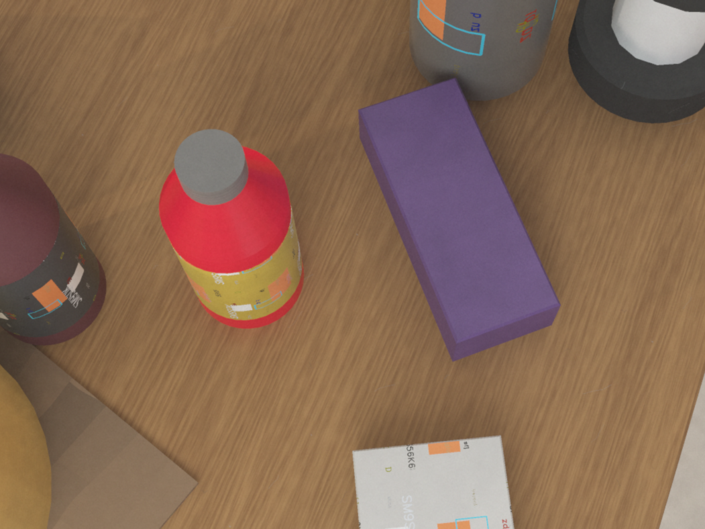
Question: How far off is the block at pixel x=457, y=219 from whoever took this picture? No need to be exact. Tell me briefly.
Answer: Approximately 56 cm.

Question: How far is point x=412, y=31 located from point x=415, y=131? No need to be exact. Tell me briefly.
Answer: About 7 cm apart.

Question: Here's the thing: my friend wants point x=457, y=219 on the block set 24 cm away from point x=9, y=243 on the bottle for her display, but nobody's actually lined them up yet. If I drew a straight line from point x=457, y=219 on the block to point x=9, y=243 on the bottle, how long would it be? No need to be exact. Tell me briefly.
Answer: Just about 22 cm.

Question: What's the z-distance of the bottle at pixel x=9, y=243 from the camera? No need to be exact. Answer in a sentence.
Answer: The bottle at pixel x=9, y=243 sits about 48 cm away.

